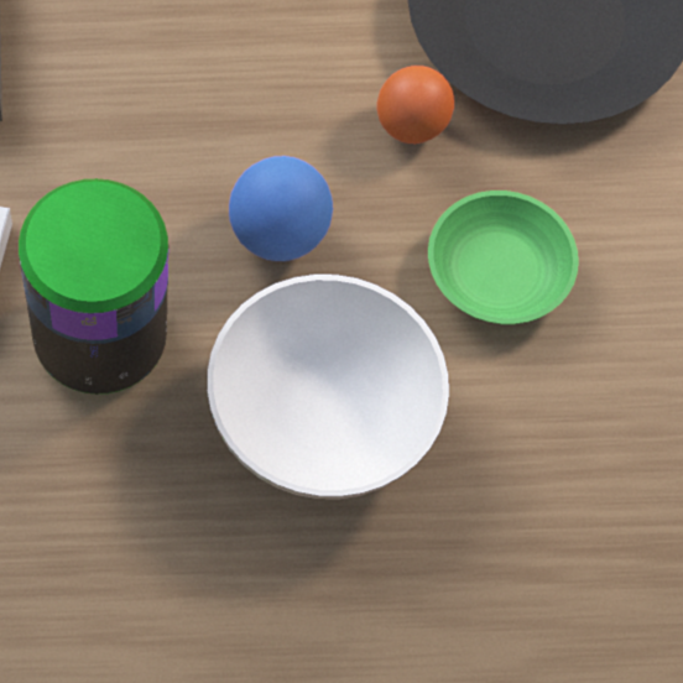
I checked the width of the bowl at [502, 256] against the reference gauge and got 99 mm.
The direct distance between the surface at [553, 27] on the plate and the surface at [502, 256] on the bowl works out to 191 mm.
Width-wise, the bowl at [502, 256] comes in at 99 mm.
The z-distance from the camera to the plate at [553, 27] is 1180 mm.
